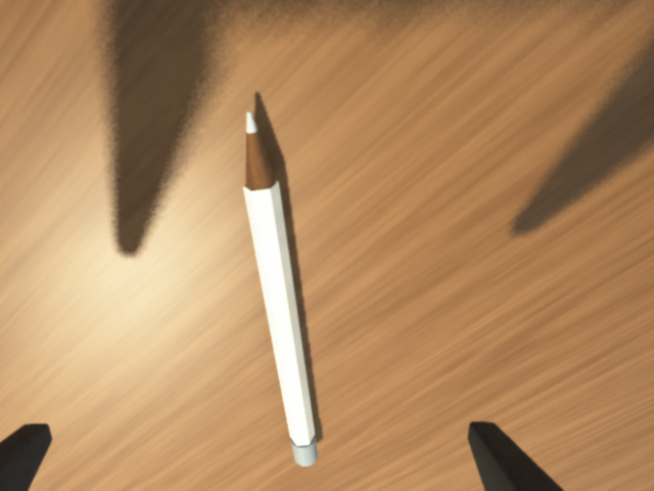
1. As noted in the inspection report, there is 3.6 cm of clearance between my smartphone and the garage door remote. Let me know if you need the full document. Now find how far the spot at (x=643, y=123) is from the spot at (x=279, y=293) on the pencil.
Roughly 9.1 cm in a straight line.
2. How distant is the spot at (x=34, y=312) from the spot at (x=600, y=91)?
I'd say 14.9 cm.
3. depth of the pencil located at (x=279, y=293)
Roughly 11.6 cm from the viewpoint.
